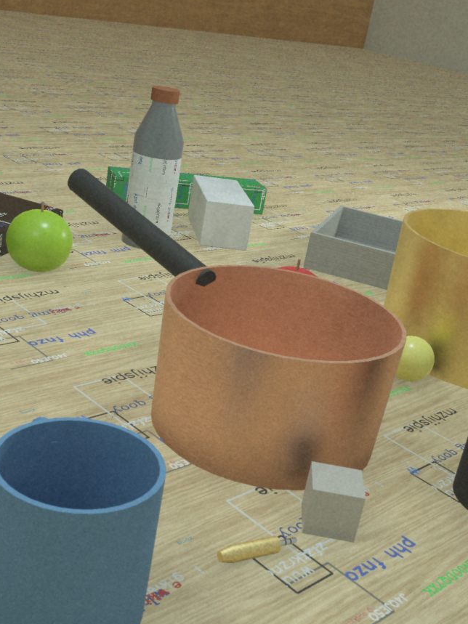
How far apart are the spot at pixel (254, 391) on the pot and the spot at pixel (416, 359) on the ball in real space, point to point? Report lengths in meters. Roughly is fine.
It's about 0.24 metres.
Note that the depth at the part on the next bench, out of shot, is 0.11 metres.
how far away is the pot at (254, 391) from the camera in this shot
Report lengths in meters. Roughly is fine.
The pot at (254, 391) sits about 0.54 metres away.
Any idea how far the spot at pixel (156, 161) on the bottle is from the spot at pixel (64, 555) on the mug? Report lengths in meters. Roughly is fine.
About 0.62 metres.
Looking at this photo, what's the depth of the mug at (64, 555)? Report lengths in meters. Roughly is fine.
0.37 metres from the camera.
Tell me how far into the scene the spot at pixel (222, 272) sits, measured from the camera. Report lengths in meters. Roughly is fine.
Depth: 0.67 metres.
